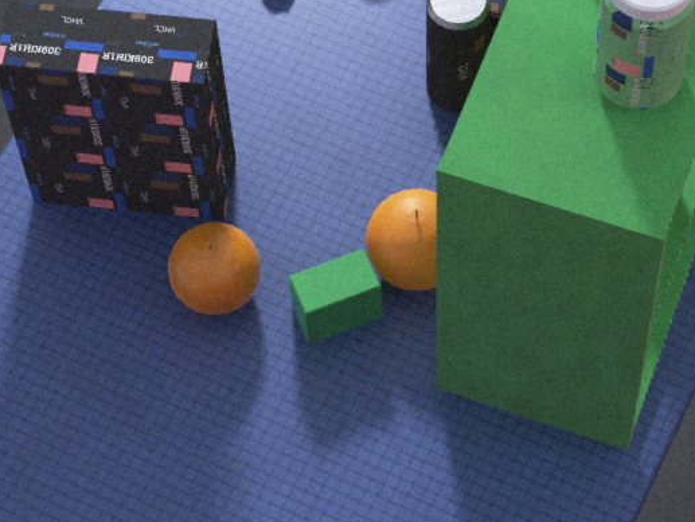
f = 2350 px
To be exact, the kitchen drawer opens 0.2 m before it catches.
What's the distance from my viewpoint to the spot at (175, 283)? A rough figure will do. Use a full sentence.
The depth of the spot at (175, 283) is 1.9 m.
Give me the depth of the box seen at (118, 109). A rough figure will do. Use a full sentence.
The box seen at (118, 109) is at a depth of 1.8 m.
